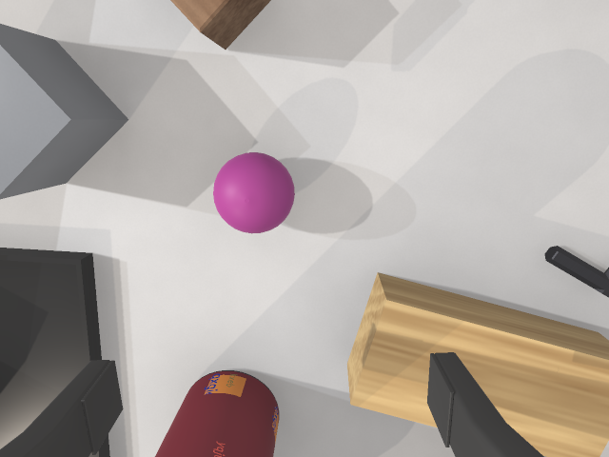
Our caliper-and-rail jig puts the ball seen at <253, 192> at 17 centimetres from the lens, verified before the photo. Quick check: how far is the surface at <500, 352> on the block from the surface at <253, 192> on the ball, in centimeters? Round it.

Approx. 13 centimetres

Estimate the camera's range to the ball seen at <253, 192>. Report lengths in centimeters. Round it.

17 centimetres

